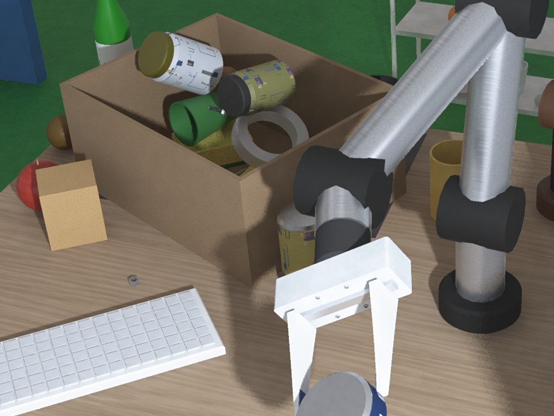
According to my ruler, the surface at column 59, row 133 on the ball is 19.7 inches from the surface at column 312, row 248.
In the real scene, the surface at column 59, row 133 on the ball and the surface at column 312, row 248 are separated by 19.7 inches, point to point.
